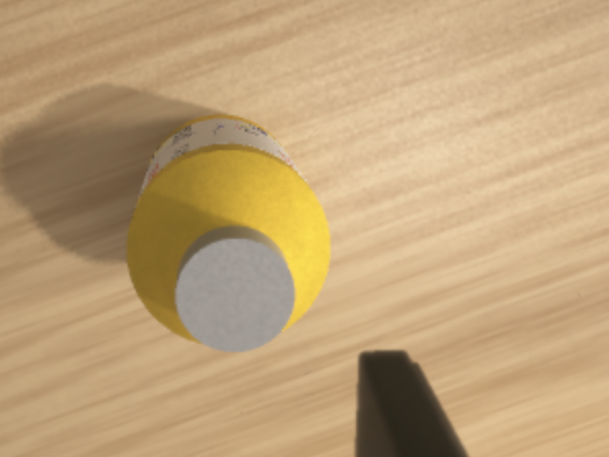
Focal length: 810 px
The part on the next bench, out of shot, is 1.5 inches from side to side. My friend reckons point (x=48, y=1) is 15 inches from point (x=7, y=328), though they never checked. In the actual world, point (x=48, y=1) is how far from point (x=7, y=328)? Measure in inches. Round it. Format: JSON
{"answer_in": 5}
